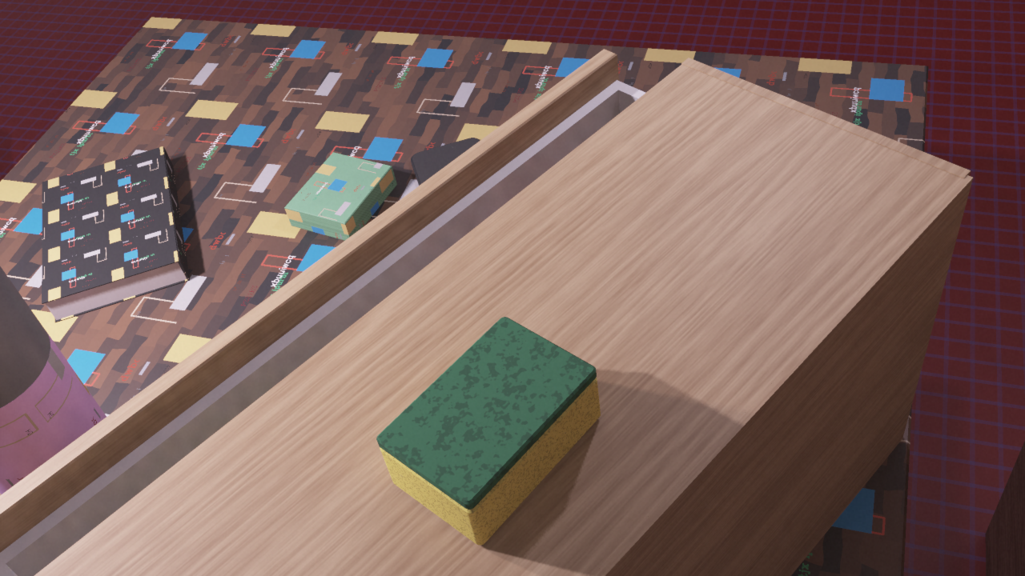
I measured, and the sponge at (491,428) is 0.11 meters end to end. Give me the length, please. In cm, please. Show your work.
Actual span: about 11.0 cm (your figure)
Answer: 11.0 cm
